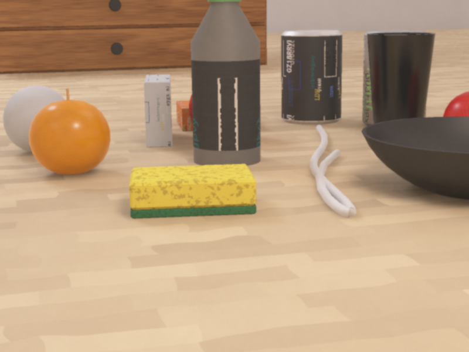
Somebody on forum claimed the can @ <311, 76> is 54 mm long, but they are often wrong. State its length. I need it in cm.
11.1 centimetres
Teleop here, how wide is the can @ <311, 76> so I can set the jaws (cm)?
7.2 centimetres
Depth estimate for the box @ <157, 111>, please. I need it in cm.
81.8 centimetres
